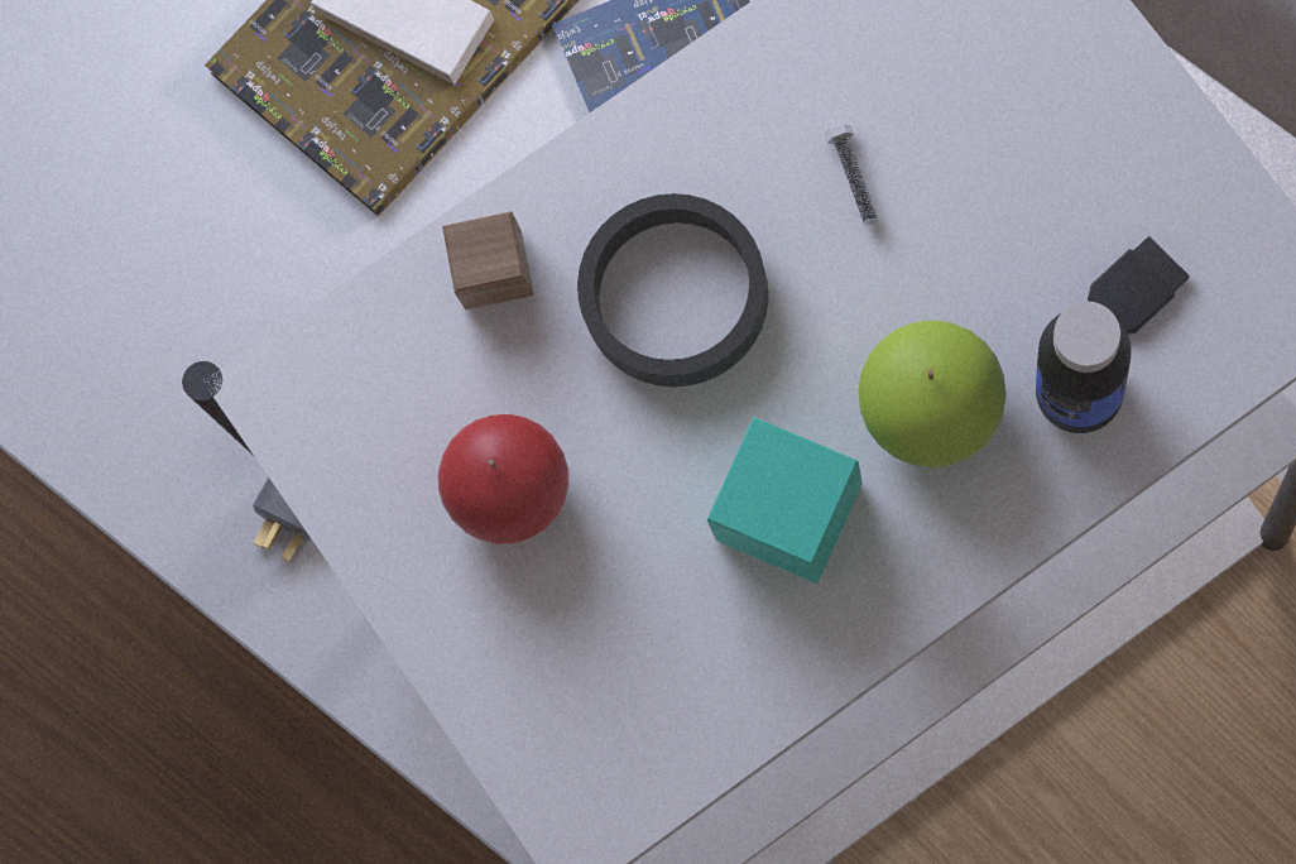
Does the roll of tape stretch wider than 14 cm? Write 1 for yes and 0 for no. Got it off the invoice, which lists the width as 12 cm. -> 0
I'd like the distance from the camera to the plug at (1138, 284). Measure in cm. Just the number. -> 197
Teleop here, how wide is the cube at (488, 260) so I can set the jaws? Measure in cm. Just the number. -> 5
